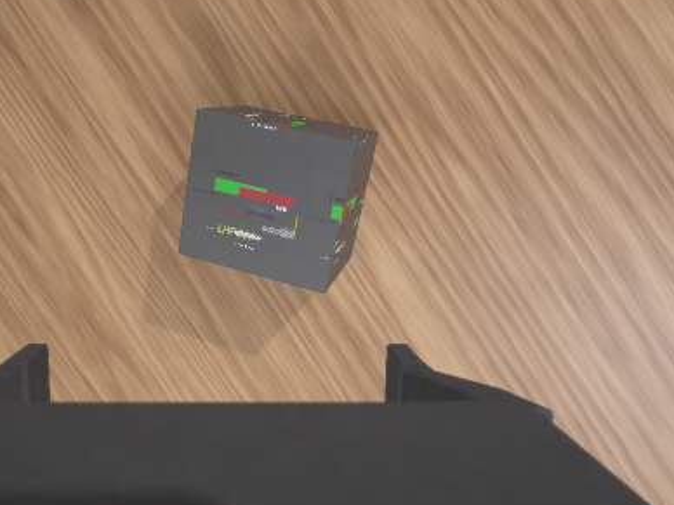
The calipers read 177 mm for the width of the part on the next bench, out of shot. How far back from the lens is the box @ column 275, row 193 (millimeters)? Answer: ~256 mm
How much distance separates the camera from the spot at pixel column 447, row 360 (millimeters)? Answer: ~328 mm
